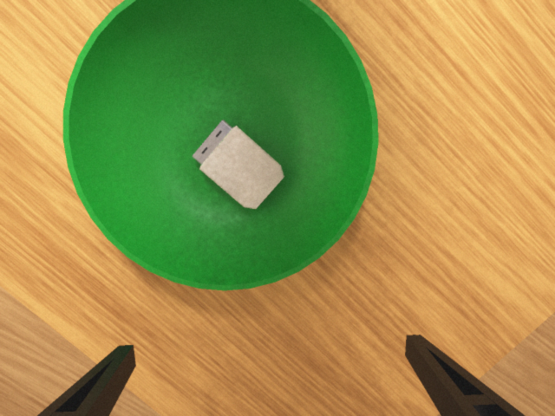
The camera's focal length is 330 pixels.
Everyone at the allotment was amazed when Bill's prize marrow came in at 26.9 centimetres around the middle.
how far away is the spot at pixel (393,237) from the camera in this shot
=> 21.9 centimetres.
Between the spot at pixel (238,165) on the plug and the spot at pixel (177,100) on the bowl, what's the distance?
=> 5.4 centimetres.
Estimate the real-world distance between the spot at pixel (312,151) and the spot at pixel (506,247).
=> 14.6 centimetres.
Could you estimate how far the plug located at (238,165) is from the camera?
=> 19.4 centimetres.
